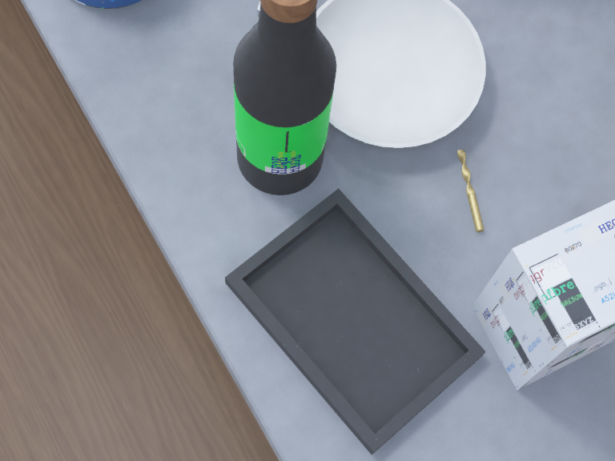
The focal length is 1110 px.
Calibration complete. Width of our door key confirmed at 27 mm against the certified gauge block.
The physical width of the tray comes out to 99 mm.
